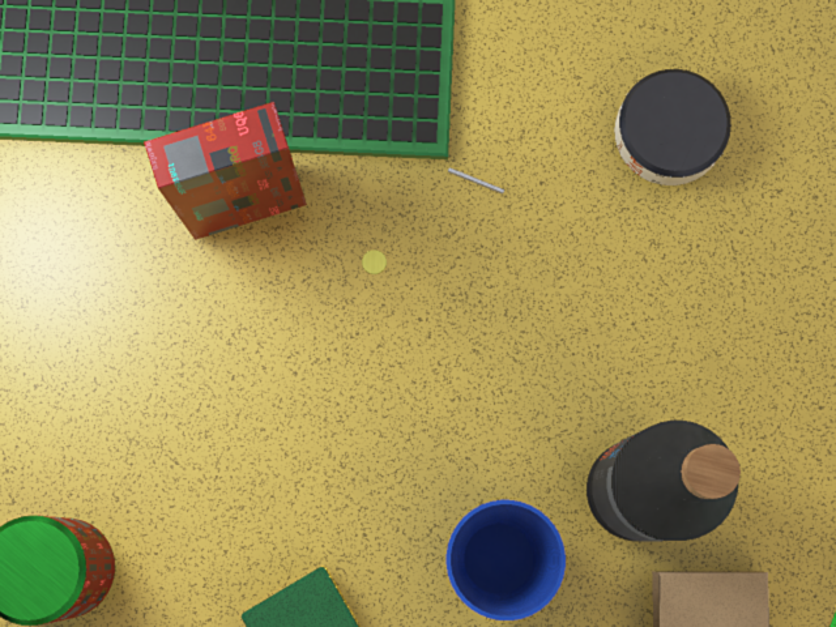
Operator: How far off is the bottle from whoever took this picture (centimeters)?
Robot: 91.9 cm
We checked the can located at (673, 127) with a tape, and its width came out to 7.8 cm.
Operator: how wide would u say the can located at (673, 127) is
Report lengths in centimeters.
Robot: 7.8 cm
